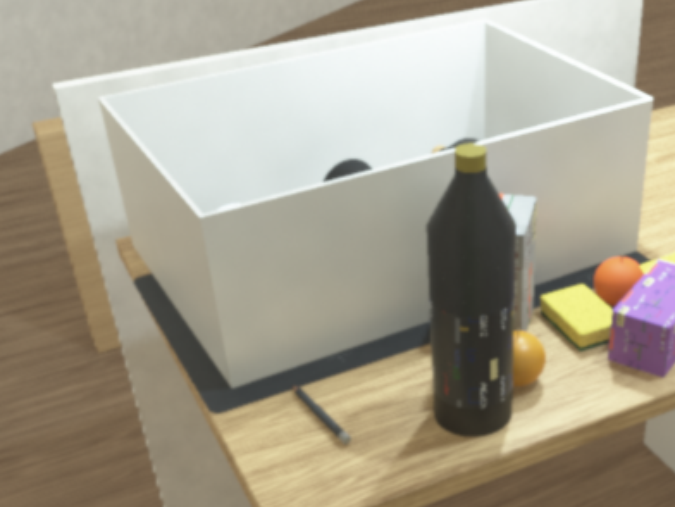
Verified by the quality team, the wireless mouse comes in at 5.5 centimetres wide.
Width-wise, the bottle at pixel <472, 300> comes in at 8.4 centimetres.
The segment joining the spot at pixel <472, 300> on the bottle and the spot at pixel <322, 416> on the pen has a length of 23.4 centimetres.
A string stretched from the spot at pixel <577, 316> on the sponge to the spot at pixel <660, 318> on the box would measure 11.9 centimetres.
